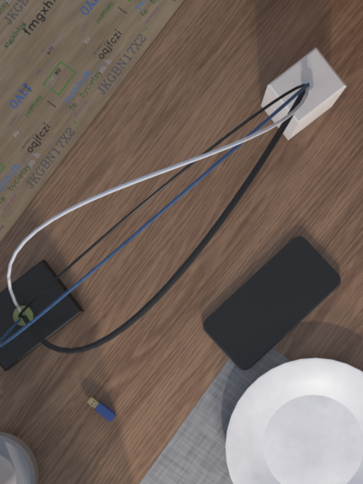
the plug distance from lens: 130 cm
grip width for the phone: 8 cm
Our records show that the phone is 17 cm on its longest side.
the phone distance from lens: 141 cm
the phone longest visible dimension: 17 cm
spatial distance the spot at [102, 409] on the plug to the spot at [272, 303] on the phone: 25 cm
